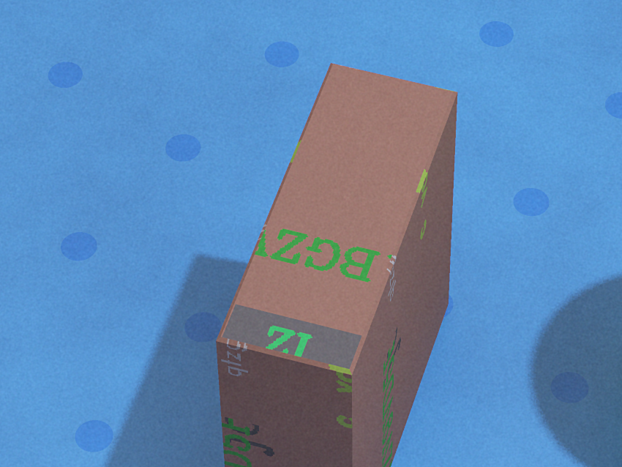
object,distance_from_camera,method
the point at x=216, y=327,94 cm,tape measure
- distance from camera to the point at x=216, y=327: 94 cm
